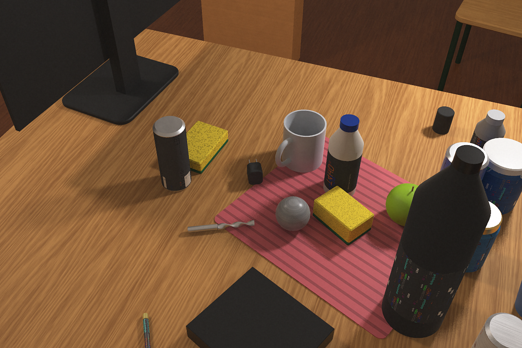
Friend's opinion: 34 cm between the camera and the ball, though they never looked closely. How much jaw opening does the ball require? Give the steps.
Depth ~ 88.7 cm
Edge pixels: (275, 213), (310, 213)
Apparent span = 310 - 275 = 35 px
Focal length ~ 550 px
Physical span = depth * apparent span / focal length = 88.7 * 35 / 550 = 5.6 cm
